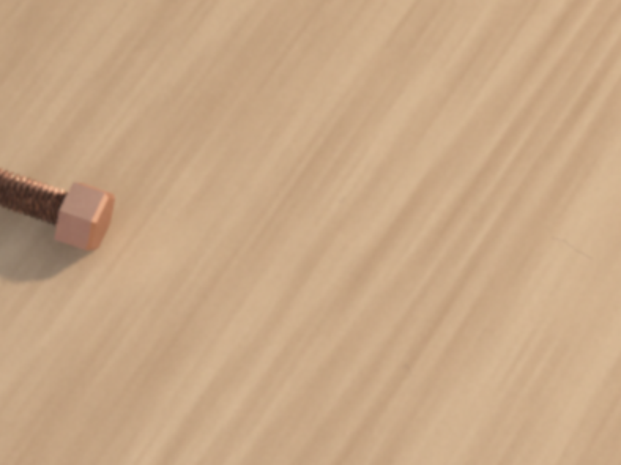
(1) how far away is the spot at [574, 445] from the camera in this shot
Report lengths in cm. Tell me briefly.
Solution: 64 centimeters or so.
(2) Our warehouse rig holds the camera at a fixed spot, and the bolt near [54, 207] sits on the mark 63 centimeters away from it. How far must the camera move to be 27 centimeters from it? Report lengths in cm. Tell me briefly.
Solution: It works out to 36 centimeters.
